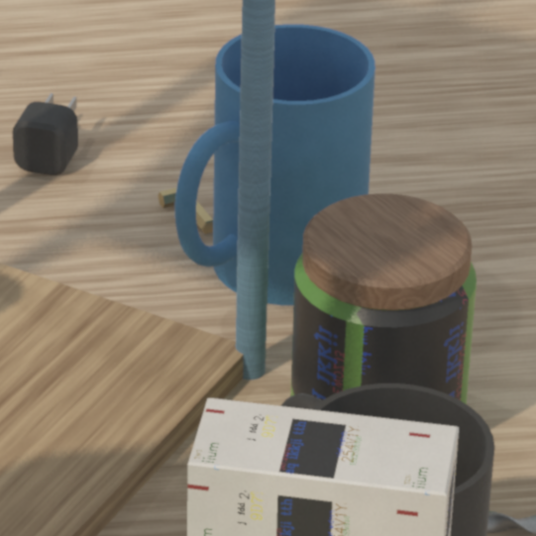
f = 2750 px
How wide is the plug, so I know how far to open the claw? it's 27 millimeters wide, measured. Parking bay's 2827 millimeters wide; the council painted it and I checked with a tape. 27 millimeters
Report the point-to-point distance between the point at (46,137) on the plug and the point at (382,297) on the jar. About 240 millimeters
